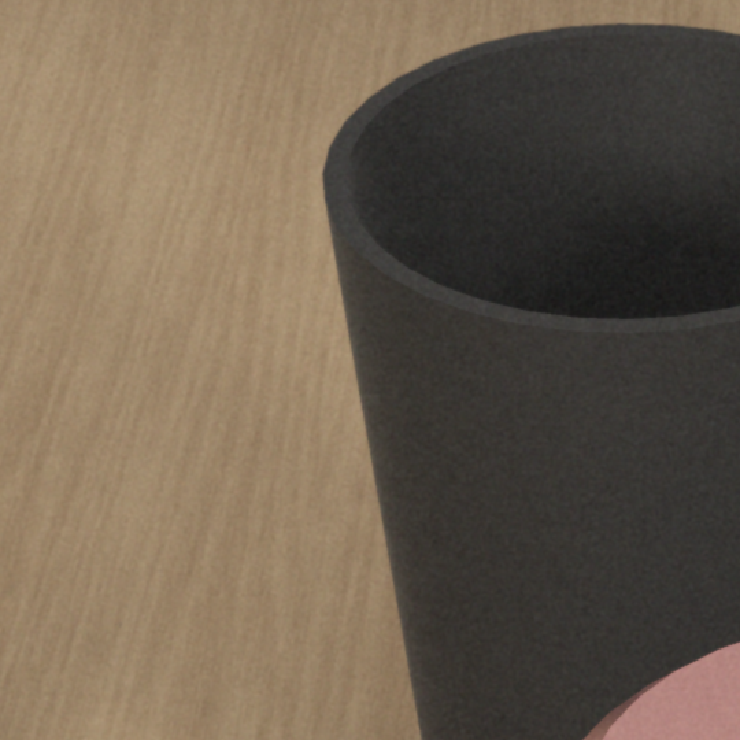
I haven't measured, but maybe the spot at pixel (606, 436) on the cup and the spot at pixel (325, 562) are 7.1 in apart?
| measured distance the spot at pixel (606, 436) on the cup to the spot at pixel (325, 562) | 5.5 in |
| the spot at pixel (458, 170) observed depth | 22.7 in |
